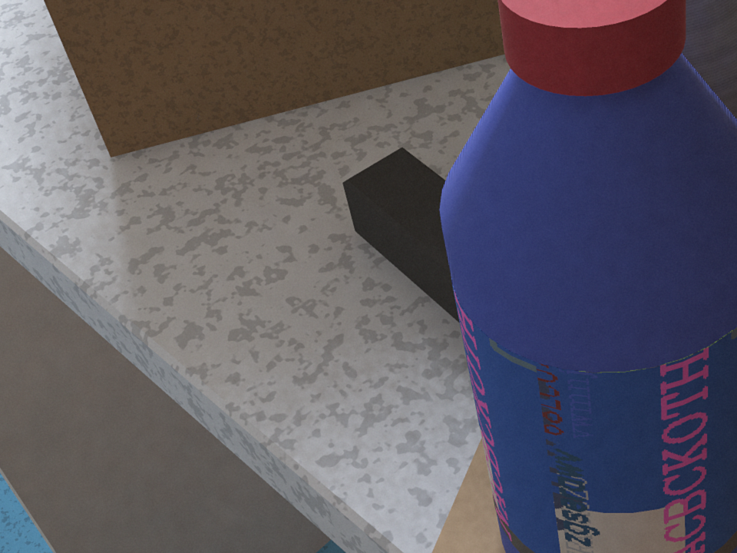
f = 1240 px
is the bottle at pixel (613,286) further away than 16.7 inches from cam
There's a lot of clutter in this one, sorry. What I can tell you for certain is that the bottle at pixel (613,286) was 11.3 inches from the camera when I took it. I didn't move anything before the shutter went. no
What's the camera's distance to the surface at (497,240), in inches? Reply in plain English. Relative to the camera, the surface at (497,240) sits at a depth of 11.7 inches.
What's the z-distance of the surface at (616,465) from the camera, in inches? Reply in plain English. The depth of the surface at (616,465) is 13 inches.
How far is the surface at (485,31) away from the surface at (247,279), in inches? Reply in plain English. The distance from the surface at (485,31) to the surface at (247,279) is 7 inches.
